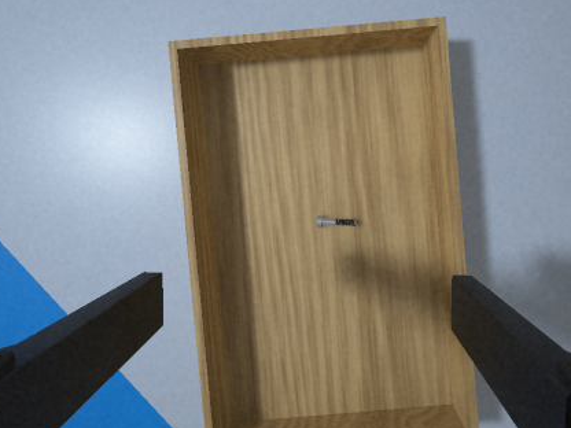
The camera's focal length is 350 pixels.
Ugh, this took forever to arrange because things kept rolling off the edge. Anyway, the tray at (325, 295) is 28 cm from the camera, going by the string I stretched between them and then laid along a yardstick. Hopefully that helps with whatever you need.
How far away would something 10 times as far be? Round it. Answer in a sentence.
That comes to 280 cm.
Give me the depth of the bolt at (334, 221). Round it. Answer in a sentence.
The bolt at (334, 221) sits 26 cm from the camera.
